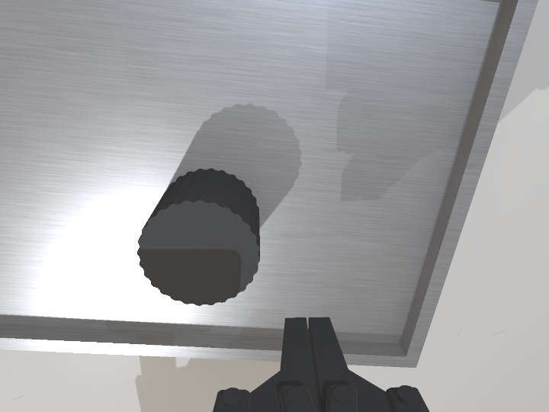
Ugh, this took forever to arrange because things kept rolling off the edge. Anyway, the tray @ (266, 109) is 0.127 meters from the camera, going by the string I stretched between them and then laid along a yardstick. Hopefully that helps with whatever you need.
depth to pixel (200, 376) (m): 0.177
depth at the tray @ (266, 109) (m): 0.127
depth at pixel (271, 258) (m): 0.15
